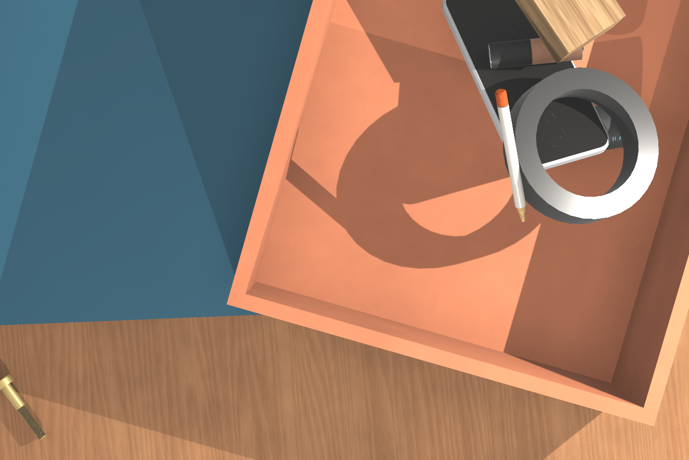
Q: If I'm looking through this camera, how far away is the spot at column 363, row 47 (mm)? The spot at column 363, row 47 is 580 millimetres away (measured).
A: 580 millimetres.
